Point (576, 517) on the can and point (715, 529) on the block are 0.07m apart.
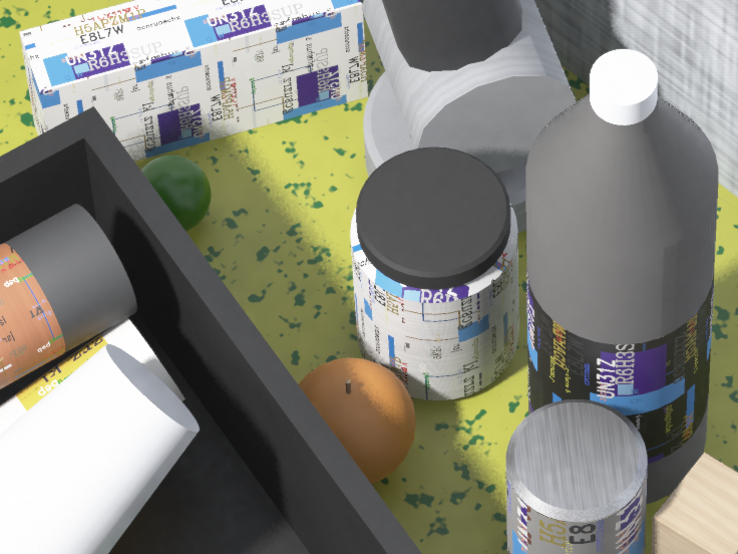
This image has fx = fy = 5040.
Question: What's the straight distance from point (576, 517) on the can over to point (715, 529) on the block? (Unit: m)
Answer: Based on your figure, 0.07m.

